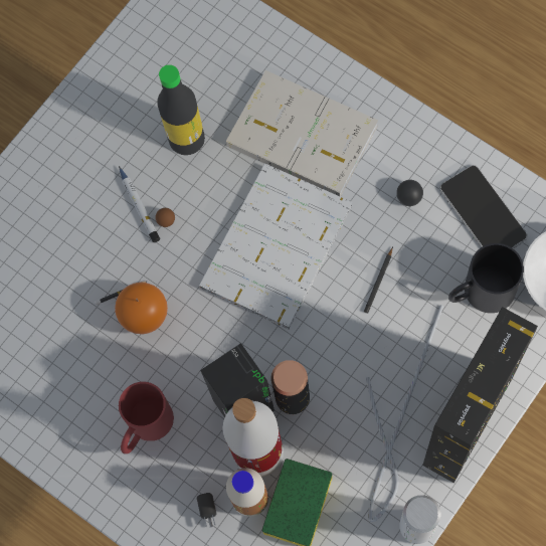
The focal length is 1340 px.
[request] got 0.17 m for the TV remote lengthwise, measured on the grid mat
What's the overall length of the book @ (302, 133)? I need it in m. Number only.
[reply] 0.21
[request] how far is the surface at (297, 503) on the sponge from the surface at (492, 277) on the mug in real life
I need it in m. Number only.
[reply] 0.47
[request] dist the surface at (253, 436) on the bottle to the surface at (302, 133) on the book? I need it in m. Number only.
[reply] 0.58
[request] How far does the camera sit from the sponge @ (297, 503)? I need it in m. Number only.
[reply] 1.99
